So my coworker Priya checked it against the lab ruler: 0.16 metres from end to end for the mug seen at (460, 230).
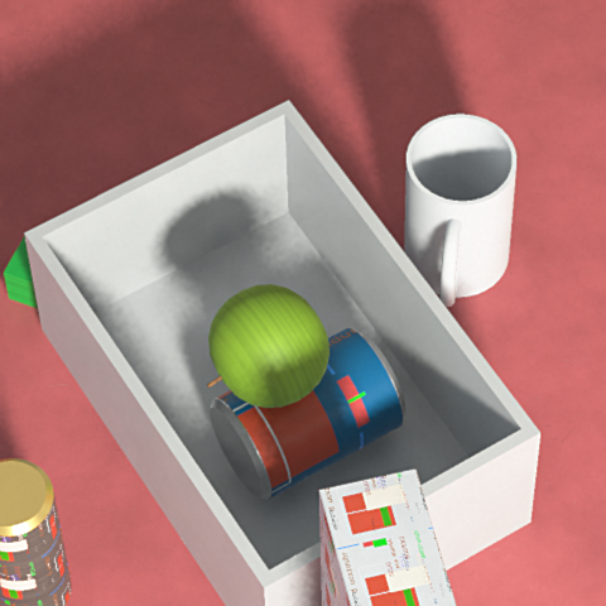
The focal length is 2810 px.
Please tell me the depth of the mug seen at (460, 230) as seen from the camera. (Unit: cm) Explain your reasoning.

Real size = 16.0 cm (from the question)
Opposite edges: (456, 296), (463, 116)
Size in the image = √((463 − 456)² + (296 − 116)²) = 180 px
Depth = focal length × real size ÷ size in the image = 2810 × 16.0 ÷ 180 = 249.8 cm
